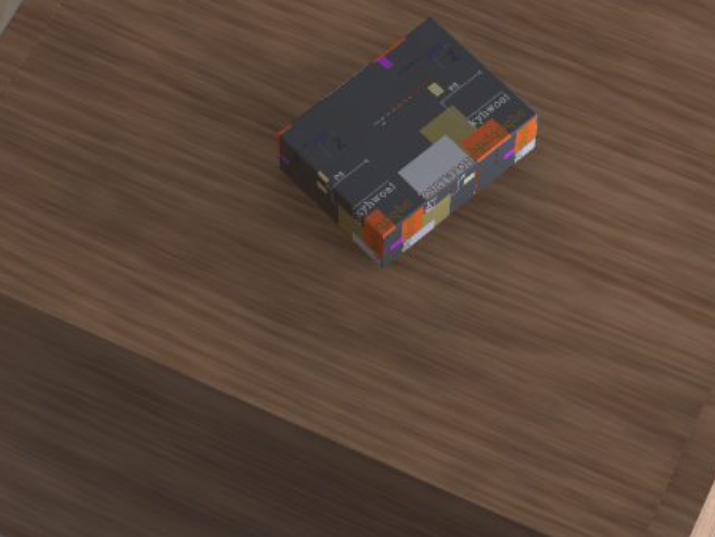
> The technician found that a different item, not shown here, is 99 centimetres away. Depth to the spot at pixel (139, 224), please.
Its depth is about 108.4 centimetres.
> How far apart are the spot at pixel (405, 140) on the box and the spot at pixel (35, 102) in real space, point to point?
About 17.2 centimetres, straight-line.
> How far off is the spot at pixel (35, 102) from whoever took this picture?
Around 111.2 centimetres.
